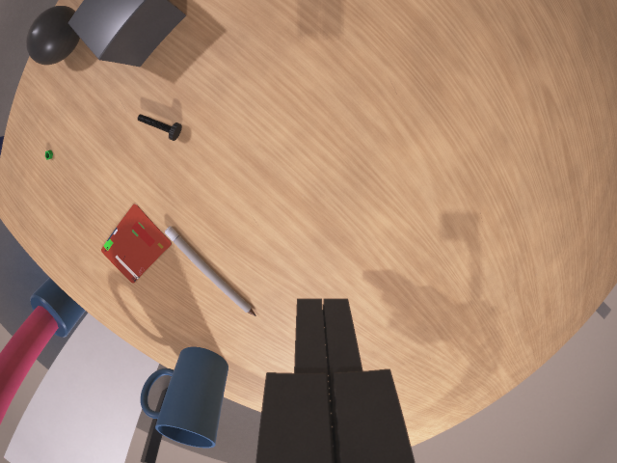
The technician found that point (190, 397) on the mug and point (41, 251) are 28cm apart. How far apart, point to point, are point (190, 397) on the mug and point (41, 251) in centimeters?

28cm

